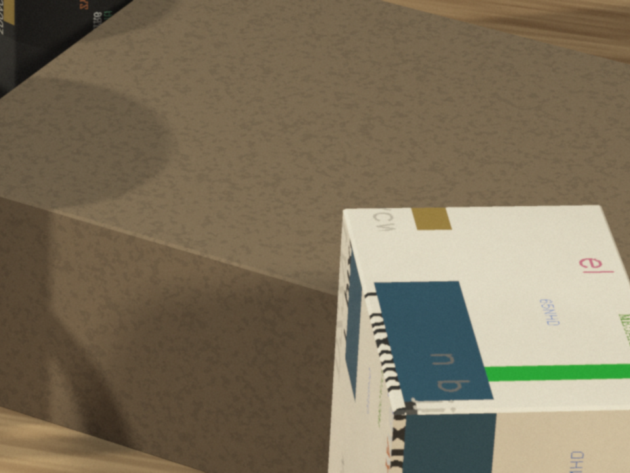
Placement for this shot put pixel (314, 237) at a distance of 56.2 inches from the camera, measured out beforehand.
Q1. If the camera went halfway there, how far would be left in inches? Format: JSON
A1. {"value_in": 28.1}

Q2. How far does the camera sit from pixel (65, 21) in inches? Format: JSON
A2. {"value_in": 65.9}

